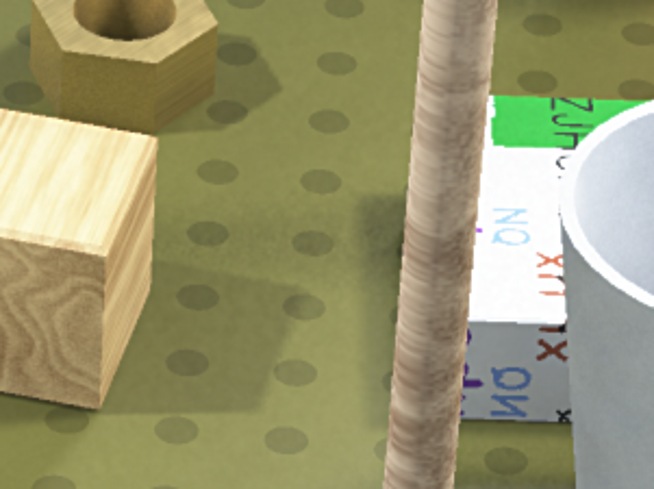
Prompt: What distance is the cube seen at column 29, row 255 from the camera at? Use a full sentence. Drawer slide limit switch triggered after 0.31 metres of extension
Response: Along the camera's viewing axis, the cube seen at column 29, row 255 is 1.22 metres out.

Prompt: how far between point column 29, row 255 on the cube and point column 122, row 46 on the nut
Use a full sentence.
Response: A string stretched from point column 29, row 255 on the cube to point column 122, row 46 on the nut would measure 0.11 metres.

